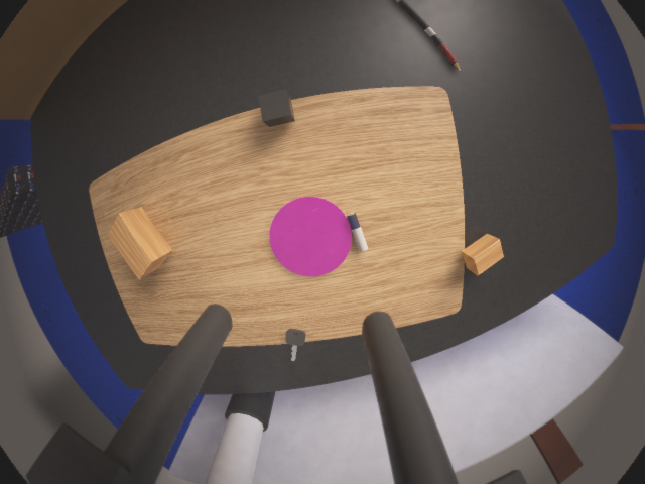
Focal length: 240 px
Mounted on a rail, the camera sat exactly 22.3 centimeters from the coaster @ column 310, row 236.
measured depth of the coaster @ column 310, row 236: 22.3 centimeters
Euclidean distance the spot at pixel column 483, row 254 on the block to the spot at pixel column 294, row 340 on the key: 22.6 centimeters
